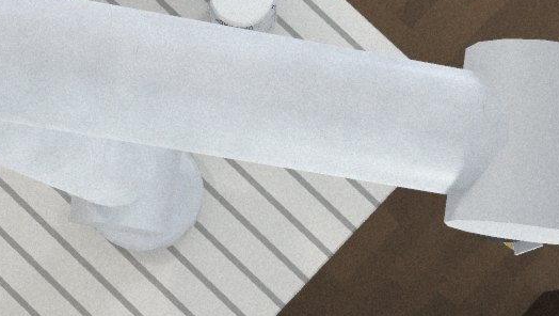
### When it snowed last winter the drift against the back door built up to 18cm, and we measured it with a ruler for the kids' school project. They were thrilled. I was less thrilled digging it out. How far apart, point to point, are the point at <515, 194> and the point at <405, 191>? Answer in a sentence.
It comes to 135.5cm.

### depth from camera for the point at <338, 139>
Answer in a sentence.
Its depth is about 73.2cm.

